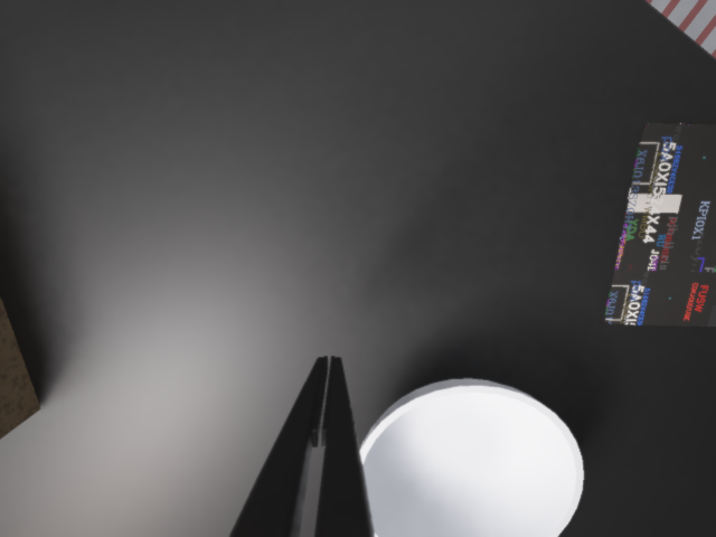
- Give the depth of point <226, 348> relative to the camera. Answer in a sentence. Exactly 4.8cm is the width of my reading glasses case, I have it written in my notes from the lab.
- I'd say 17.8cm.
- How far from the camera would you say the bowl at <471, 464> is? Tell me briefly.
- 18.9cm from the camera.
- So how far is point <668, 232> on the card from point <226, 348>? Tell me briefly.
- ~20.2cm
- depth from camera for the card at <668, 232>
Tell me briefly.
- About 16.2cm from the camera.
